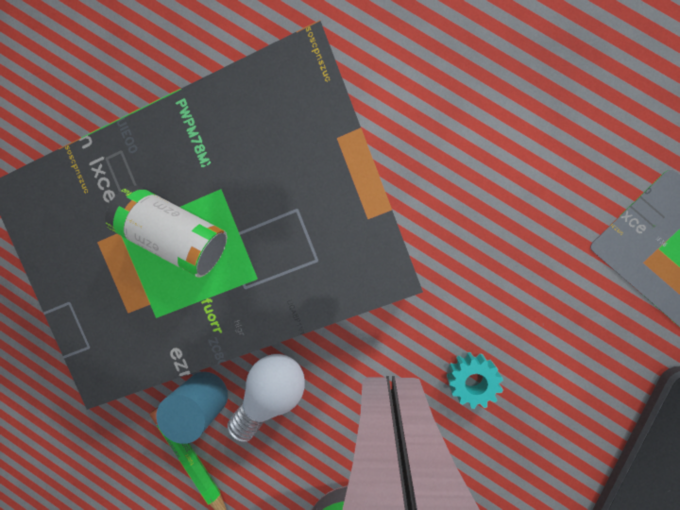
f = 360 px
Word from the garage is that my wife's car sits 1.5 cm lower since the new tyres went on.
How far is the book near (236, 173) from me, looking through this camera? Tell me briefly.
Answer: Estimated at 18.7 cm.
